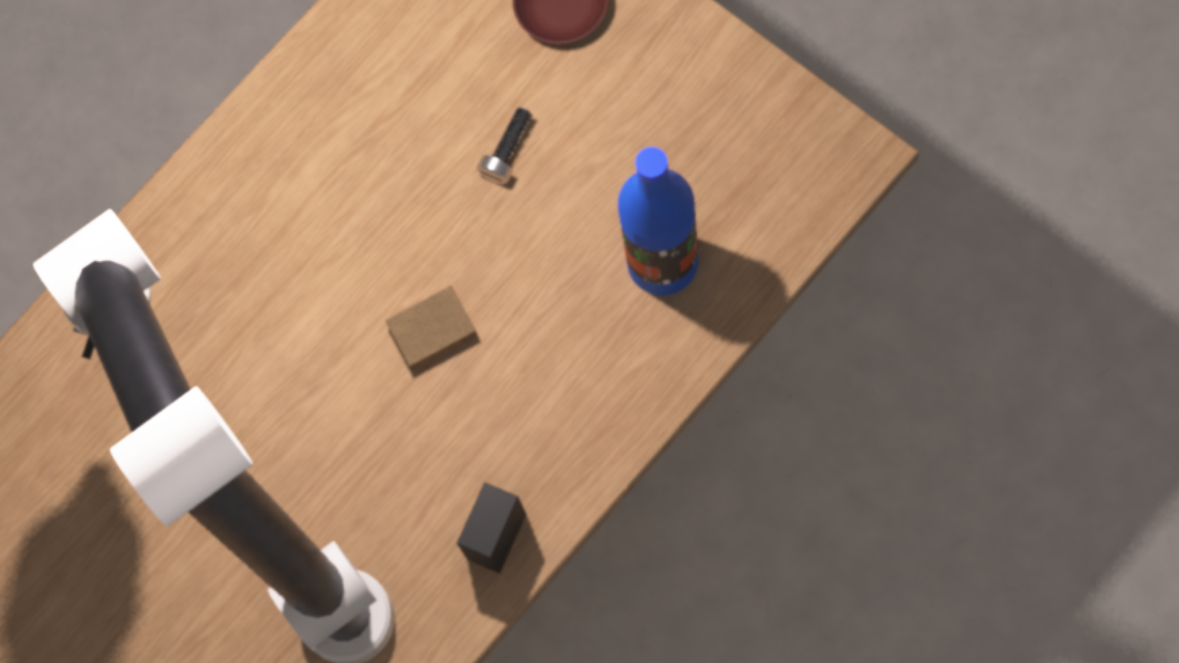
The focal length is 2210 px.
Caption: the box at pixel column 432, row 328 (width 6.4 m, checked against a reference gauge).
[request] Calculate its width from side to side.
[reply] It looks closer to 0.08 m, so I'd double-check that 6.4 m.
